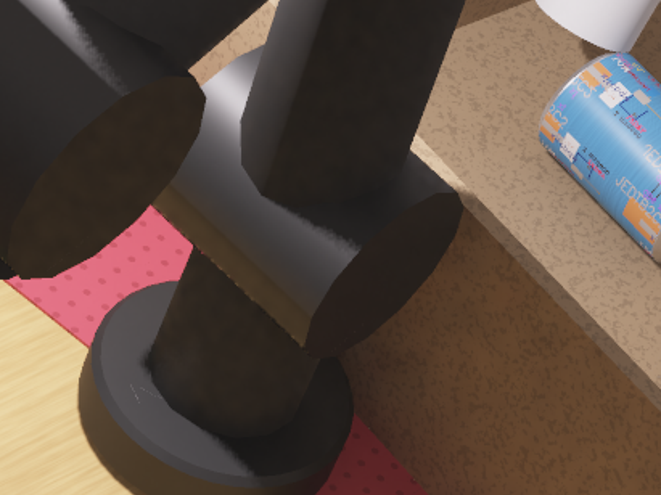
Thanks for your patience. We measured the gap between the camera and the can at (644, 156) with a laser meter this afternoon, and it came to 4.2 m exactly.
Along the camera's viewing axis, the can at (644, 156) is 4.2 m out.
